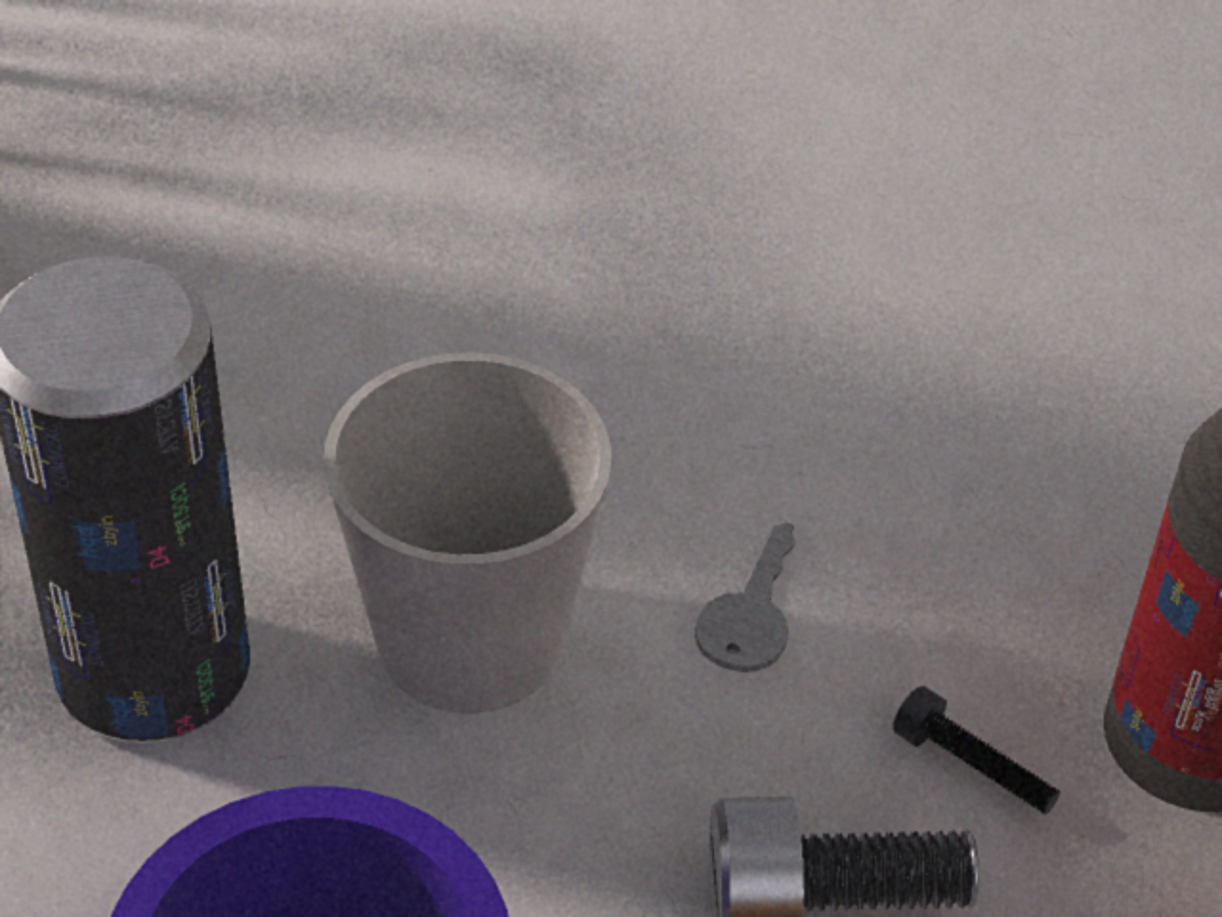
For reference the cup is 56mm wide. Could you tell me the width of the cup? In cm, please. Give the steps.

Physical span ≈ 5.6 cm (given)
There's nothing to calculate: the width is 5.6 cm.
